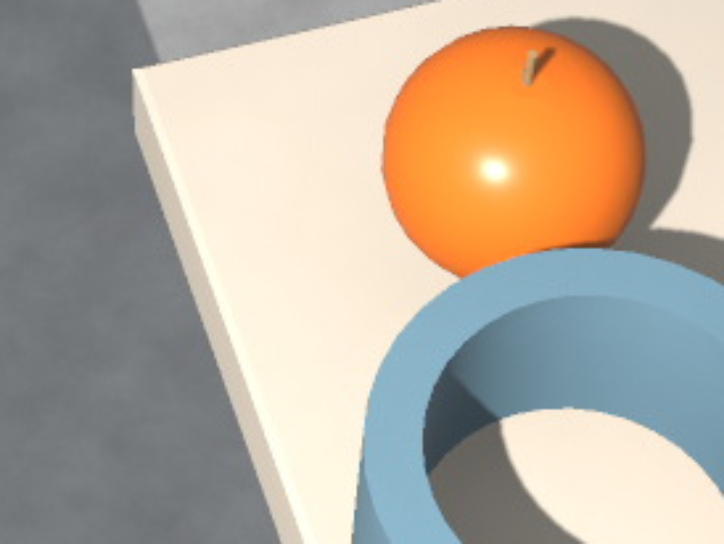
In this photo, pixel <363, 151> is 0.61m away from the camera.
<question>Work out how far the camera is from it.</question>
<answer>0.61m</answer>
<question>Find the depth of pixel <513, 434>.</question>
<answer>0.567m</answer>
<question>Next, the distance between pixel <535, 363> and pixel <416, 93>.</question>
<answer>0.067m</answer>
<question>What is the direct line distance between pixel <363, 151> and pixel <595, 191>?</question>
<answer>0.079m</answer>
